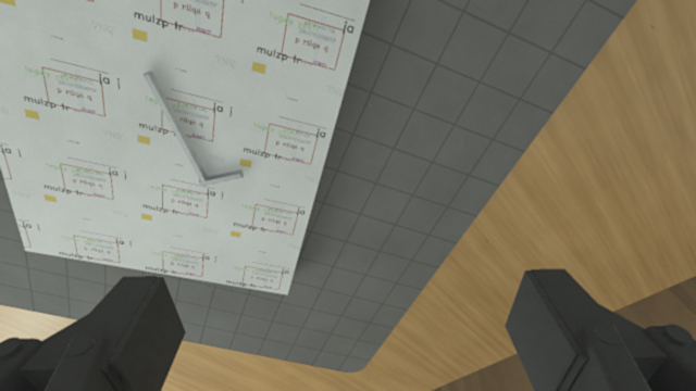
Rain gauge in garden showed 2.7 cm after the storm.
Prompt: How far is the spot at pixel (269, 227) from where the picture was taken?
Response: It's 21.4 cm away.

